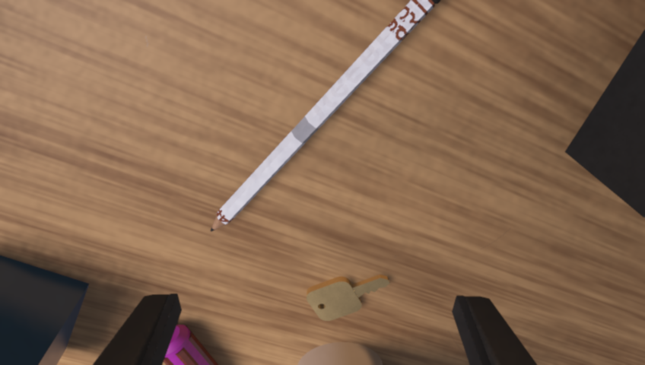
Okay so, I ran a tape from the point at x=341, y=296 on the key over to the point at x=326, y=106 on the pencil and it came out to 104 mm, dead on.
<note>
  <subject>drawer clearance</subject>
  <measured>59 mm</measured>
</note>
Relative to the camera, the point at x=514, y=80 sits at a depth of 156 mm.
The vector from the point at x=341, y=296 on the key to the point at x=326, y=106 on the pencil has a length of 104 mm.
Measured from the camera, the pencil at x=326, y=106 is 151 mm away.
